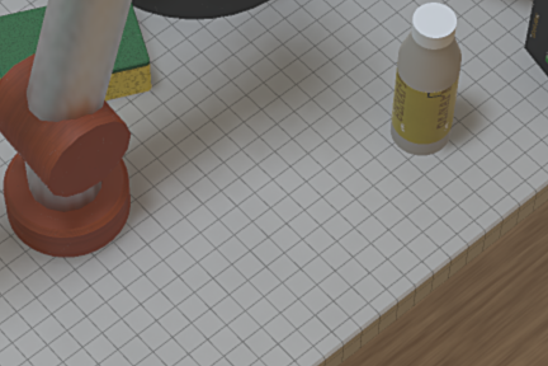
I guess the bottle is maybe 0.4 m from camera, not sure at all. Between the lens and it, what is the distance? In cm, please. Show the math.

Real span: about 4.3 cm
Opposite edges: (395, 75), (457, 82)
Span in the image = sqrt((457 - 395)^2 + (82 - 75)^2) = 62 px
Focal length: about 2110 px
Distance = focal length * real span / span in the image = 2110 * 4.3 / 62 = 146.3 cm
